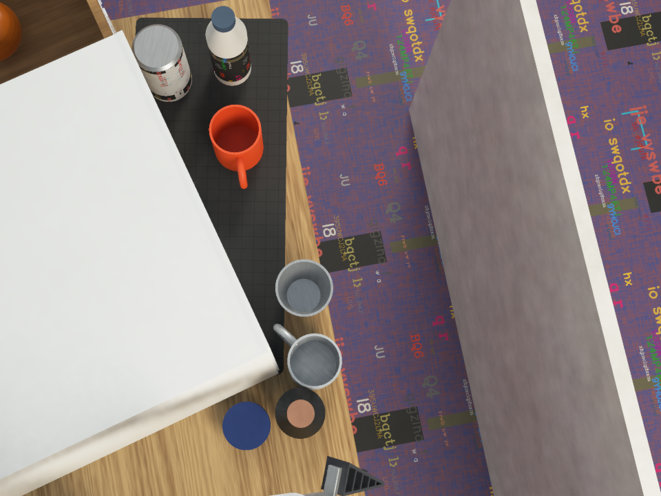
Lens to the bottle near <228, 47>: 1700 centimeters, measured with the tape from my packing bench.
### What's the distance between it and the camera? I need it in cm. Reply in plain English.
That 1700 centimeters doesn't fit this picture. I'd estimate 112.2 centimeters.

